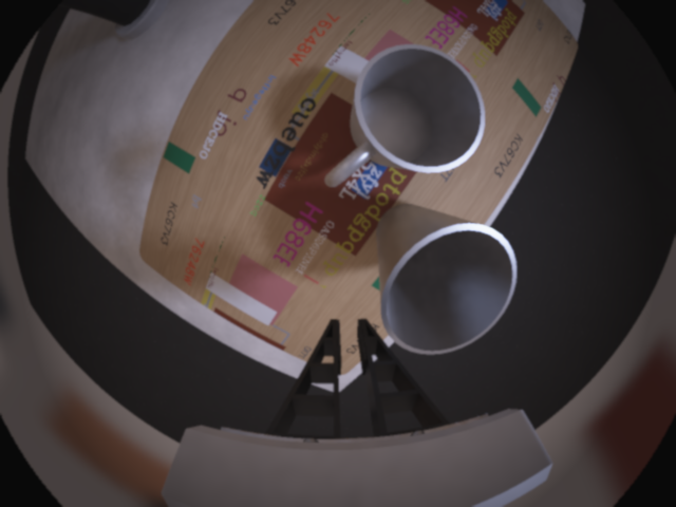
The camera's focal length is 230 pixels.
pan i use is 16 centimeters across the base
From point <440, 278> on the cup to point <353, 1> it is 27 centimeters.
